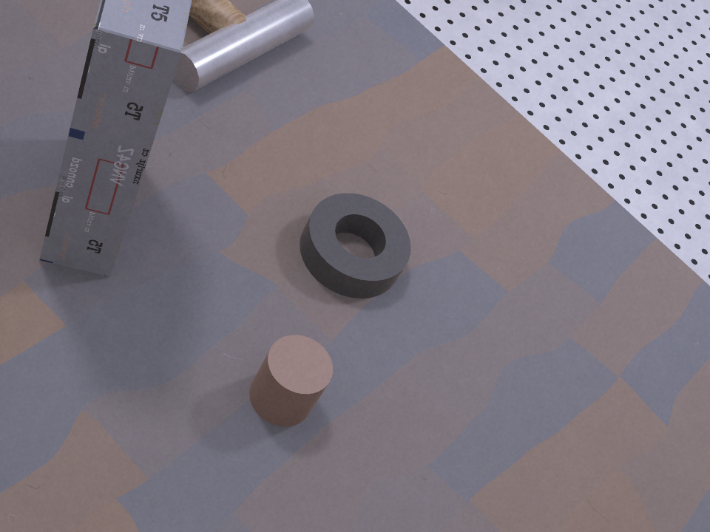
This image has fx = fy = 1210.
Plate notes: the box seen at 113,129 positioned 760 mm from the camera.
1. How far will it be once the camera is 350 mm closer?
410 mm
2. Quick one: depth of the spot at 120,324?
865 mm
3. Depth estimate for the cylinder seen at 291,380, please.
828 mm
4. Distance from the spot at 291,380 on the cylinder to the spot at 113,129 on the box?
207 mm
